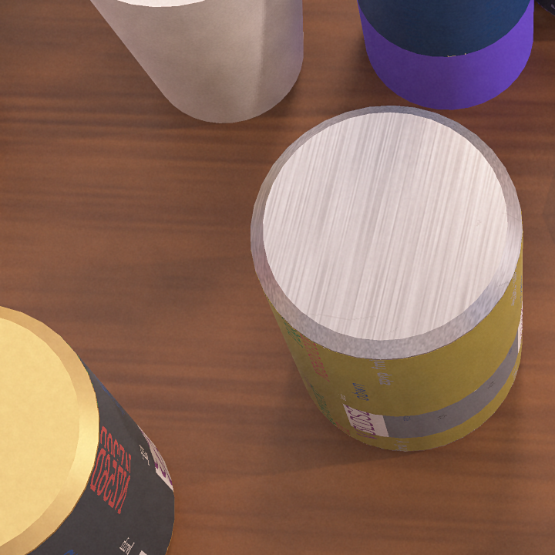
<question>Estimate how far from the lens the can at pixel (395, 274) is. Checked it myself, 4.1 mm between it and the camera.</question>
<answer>4.1 mm can't be right. It looks like about 441 mm.</answer>
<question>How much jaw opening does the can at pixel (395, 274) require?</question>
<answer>71 mm</answer>
